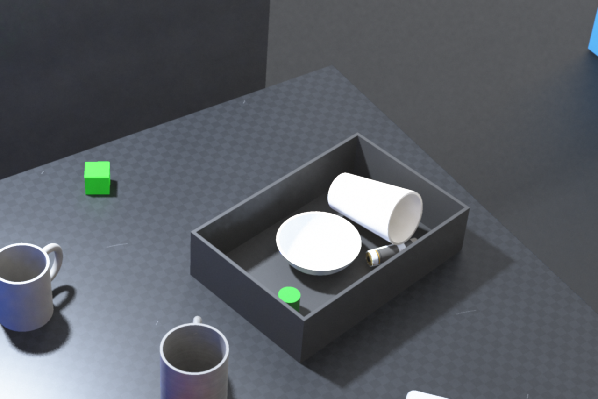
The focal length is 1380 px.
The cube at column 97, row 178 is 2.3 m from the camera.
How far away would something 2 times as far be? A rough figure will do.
4.6 m

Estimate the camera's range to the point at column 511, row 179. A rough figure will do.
approx. 4 m

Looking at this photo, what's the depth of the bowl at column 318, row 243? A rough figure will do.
approx. 2.3 m

